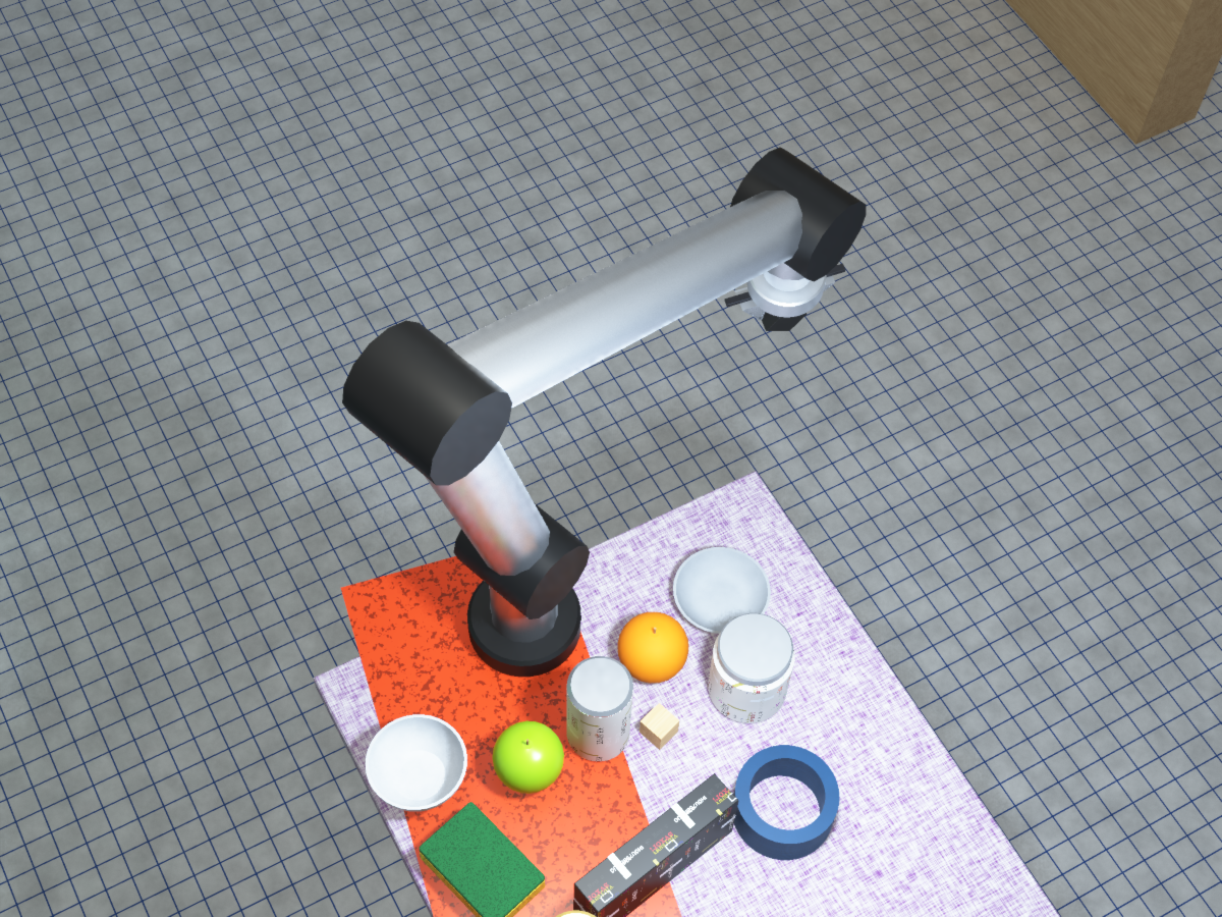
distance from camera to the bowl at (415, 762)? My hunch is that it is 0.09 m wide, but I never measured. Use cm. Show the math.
True span ≈ 10.0 cm
Opposite edges: (381, 798), (451, 727)
Span in pixels = √((451 − 381)² + (798 − 727)²) = 100 px
Focal length ≈ 1830 px
Distance from the camera = focal length × true span / span in pixels = 1830 × 10.0 / 100 = 183.0 cm
